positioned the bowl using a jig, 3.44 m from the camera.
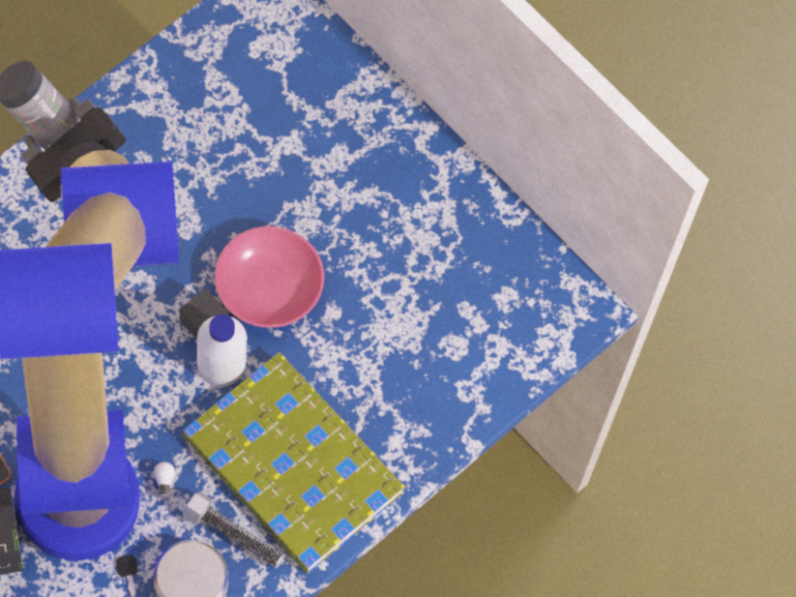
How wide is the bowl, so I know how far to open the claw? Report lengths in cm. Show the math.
Depth ≈ 344.0 cm (given)
Endpoints: (216, 276), (323, 276)
Size in the image = 323 - 216 = 107 px
Focal length ≈ 2890 px
Actual size = depth * size in the image / focal length = 344.0 * 107 / 2890 = 12.7 cm
